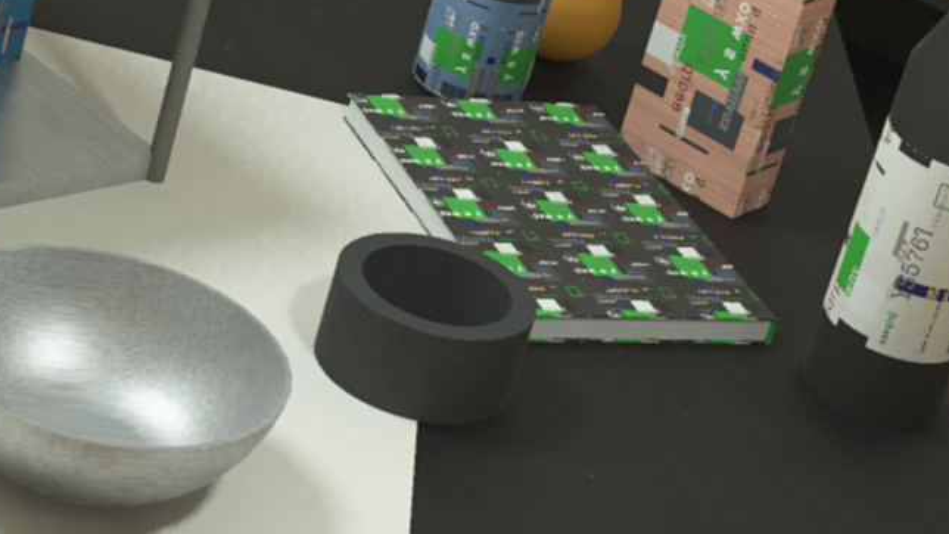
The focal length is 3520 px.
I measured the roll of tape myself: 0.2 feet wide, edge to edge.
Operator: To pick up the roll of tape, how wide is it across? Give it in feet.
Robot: 0.2 feet
